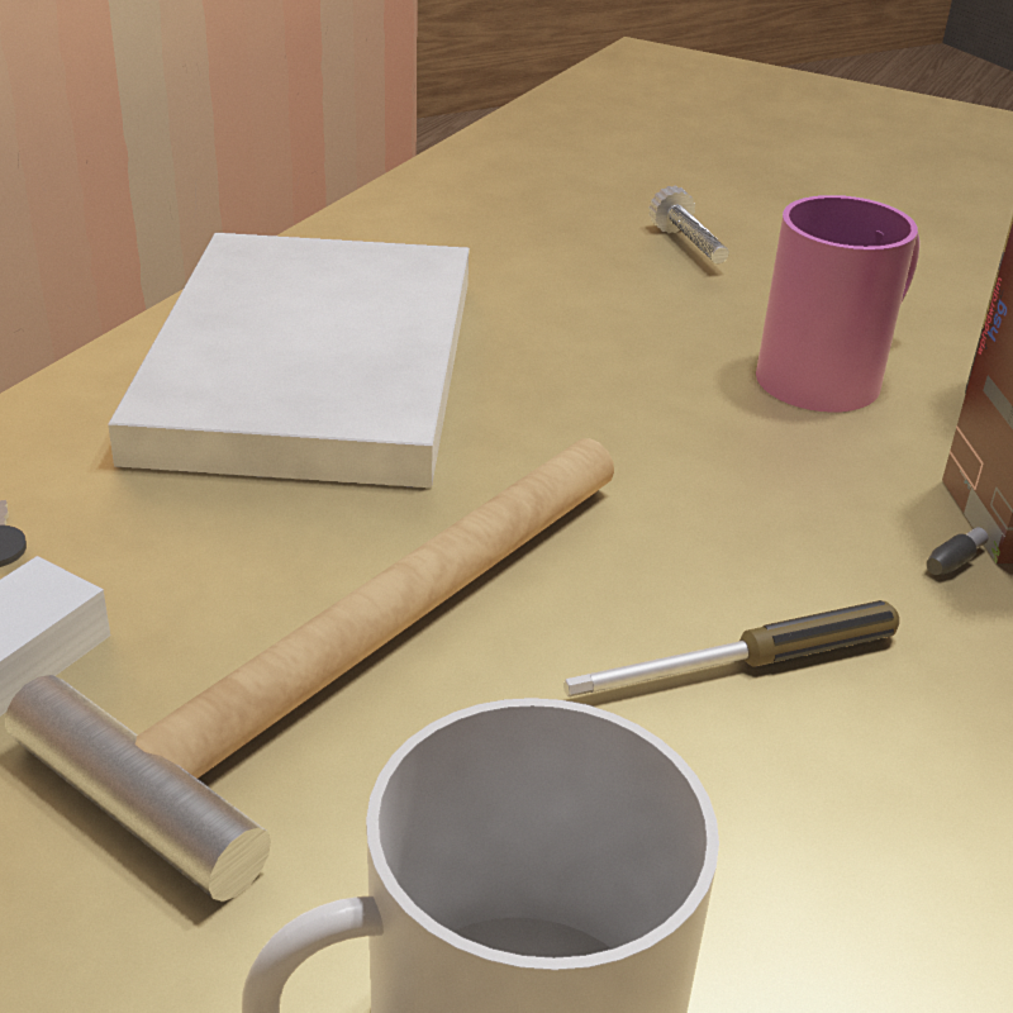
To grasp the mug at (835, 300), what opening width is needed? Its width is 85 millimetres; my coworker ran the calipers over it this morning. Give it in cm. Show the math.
Actual size ≈ 8.5 cm (from the question)
No estimate is needed, so the answer is 8.5 cm.
